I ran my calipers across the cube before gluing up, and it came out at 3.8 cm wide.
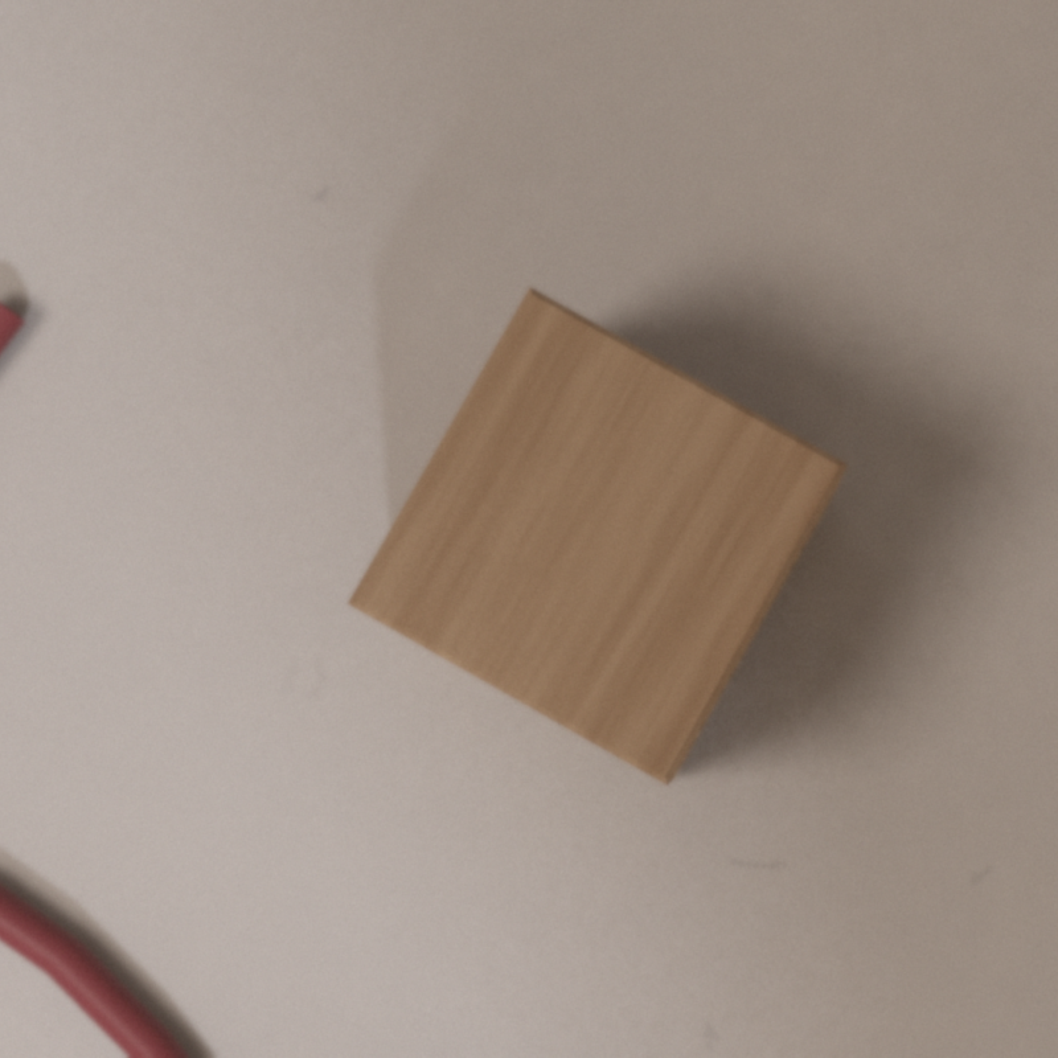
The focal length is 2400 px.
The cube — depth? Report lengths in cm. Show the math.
Actual size ≈ 3.8 cm (from the question)
Opposite edges: (439, 445), (759, 626)
Size in the image = √((759 - 439)² + (626 - 445)²) = 368 px
Depth = focal length · actual size / size in the image = 2400 · 3.8 / 368 = 24.8 cm
